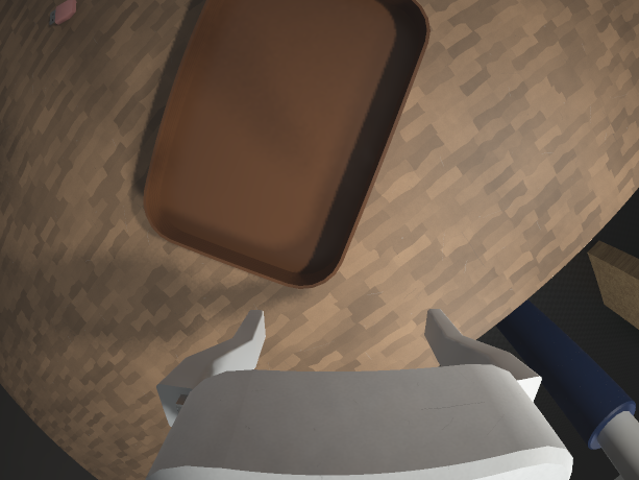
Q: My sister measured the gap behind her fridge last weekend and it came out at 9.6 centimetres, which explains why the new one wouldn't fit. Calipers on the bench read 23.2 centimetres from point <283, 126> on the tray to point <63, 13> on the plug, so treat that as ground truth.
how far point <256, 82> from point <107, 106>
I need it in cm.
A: 12.3
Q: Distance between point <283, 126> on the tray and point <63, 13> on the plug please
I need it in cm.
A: 23.2
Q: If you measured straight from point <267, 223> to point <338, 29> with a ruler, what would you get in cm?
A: 14
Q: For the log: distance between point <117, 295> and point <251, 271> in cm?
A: 14
